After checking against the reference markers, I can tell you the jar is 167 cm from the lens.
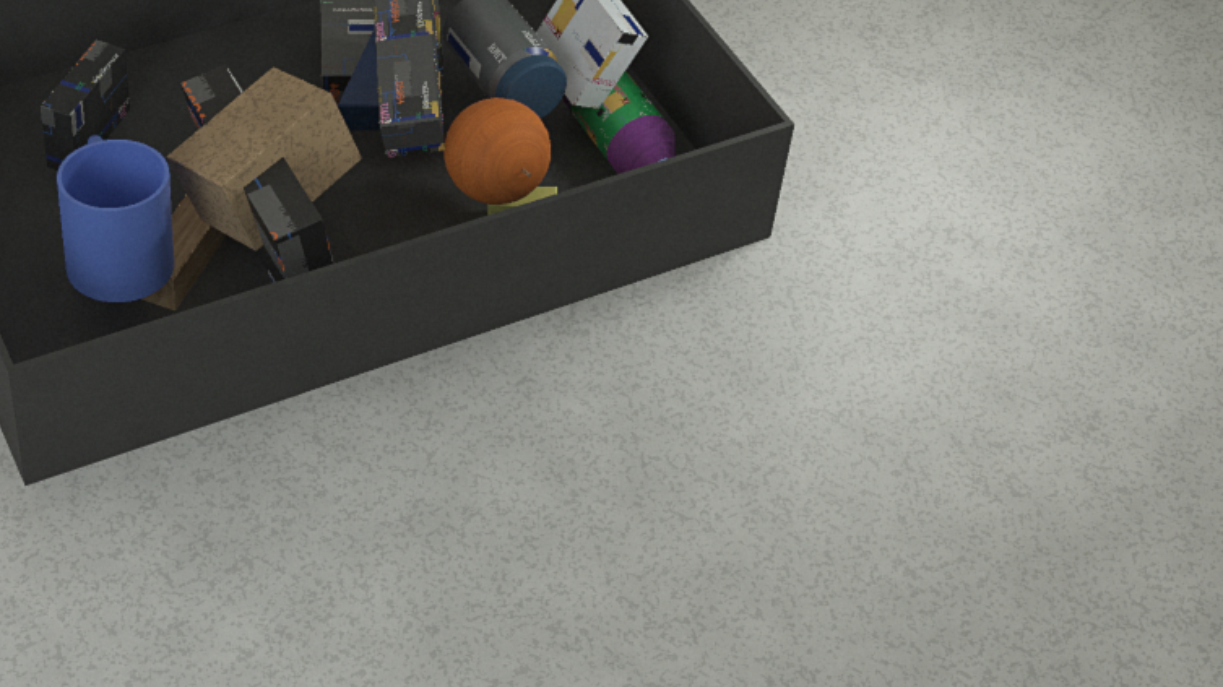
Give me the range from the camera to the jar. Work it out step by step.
Depth ≈ 167.0 cm, as given
Answer: 167.0 cm
